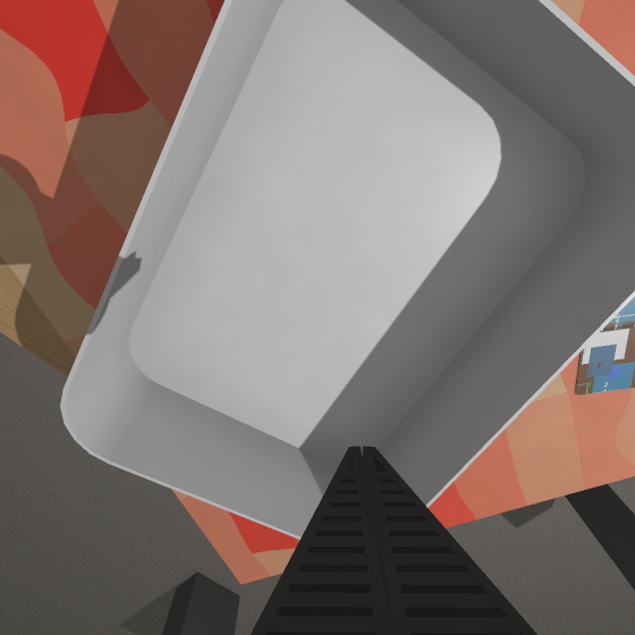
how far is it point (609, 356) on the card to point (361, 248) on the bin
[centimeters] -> 20.3 centimeters
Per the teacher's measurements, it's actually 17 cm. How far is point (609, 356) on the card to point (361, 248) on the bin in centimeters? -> 17 centimeters
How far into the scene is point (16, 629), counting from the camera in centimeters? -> 155.2 centimeters
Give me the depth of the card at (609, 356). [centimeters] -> 23.7 centimeters
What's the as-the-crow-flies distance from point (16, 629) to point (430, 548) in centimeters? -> 228.5 centimeters
